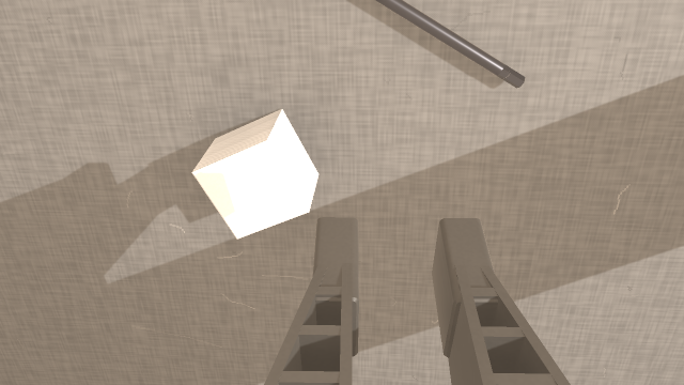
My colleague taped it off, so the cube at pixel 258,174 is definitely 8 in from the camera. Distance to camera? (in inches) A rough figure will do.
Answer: 8 in.
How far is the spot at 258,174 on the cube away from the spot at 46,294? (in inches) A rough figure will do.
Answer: ~6 in.
